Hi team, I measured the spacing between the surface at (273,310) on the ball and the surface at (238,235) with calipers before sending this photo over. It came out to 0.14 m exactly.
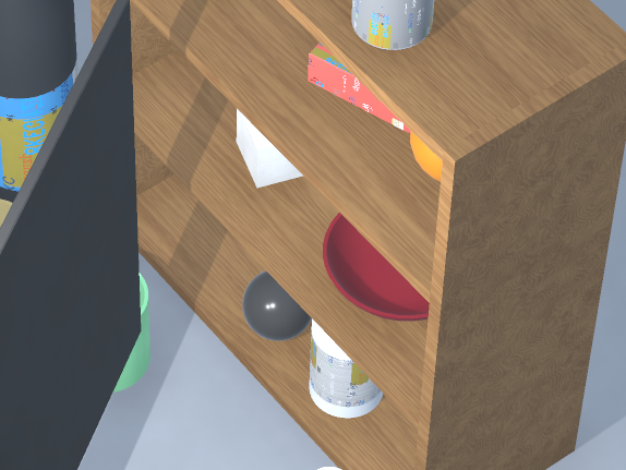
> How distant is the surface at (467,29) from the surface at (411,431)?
0.62 m
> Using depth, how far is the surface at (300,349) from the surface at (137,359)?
0.18 m
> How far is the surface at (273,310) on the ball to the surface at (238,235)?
0.14 m
